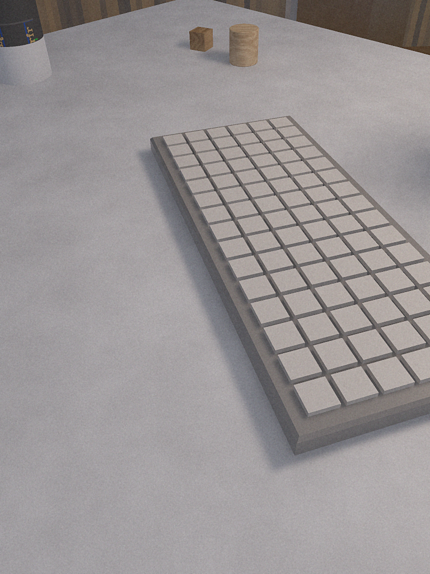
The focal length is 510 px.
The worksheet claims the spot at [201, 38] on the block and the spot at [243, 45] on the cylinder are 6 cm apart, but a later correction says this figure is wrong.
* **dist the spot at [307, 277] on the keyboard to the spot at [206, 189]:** 11 cm
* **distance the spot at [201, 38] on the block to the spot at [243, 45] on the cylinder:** 8 cm
